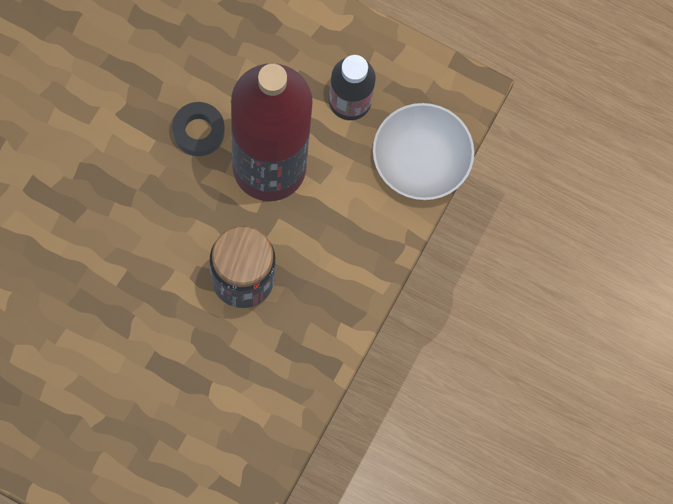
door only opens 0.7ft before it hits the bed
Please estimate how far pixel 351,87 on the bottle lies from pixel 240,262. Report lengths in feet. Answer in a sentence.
It's about 0.8ft.
